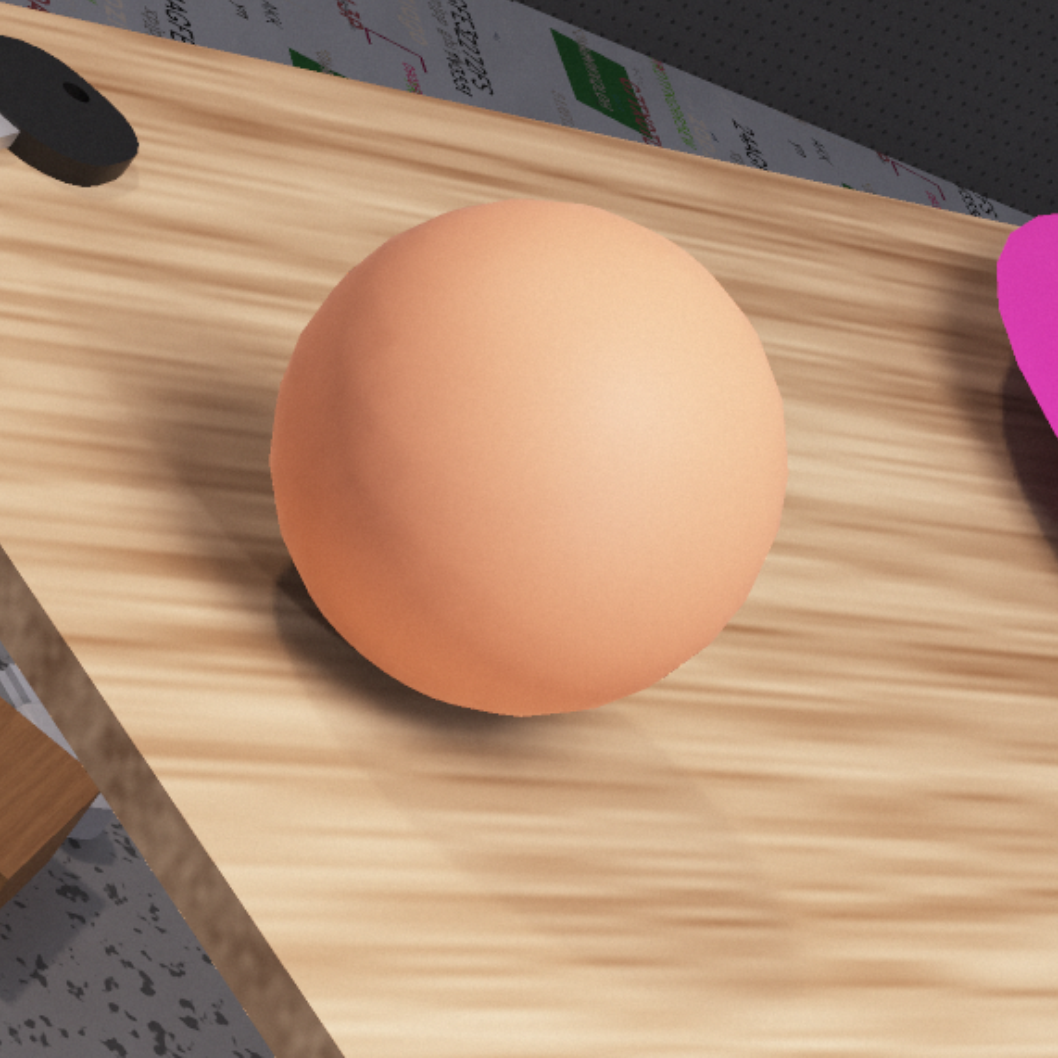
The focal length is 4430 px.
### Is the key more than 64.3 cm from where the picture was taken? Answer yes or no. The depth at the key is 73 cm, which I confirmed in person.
Yes

